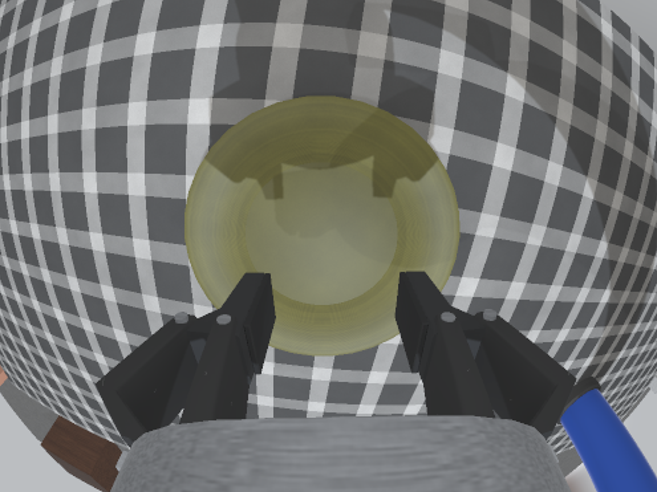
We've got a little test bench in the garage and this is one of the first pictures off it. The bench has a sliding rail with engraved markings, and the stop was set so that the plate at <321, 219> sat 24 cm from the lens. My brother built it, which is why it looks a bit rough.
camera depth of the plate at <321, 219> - 24 cm
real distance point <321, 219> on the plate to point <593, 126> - 31.2 cm
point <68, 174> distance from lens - 22.2 cm
